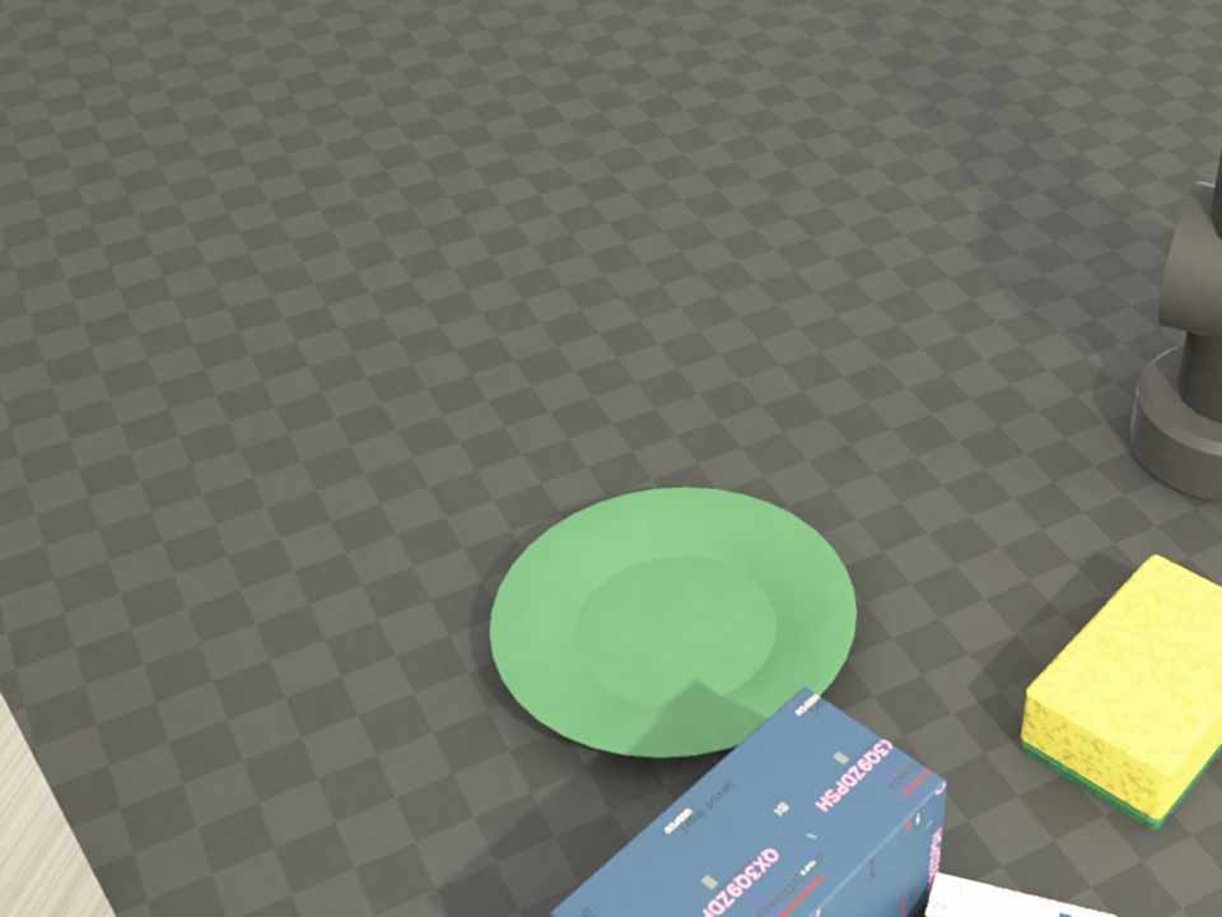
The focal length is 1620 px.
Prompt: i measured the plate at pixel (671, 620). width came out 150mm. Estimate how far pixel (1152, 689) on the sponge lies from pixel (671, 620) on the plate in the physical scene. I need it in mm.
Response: about 202mm

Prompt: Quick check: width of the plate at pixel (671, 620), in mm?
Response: 150mm

